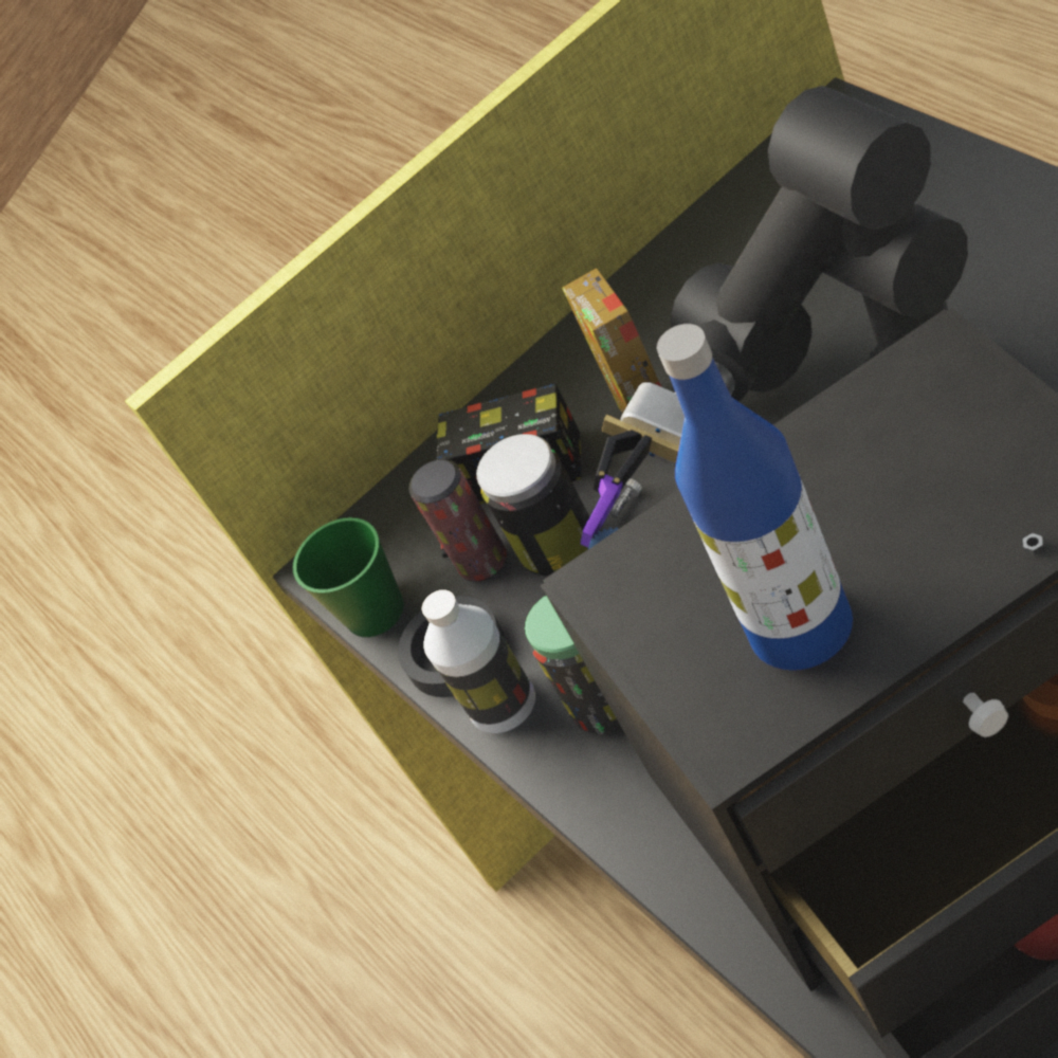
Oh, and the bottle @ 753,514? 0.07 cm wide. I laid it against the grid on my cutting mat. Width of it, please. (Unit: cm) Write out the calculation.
0.07 cm can't be right, so I'll go by the picture.
Distance from the camera ≈ 125.4 cm
Endpoints: (692, 516), (799, 475)
Apparent size = √((799 − 692)² + (516 − 475)²) = 115 px
Focal length ≈ 1930 px
Actual size = distance from the camera × apparent size / focal length = 125.4 × 115 / 1930 = 7.5 cm
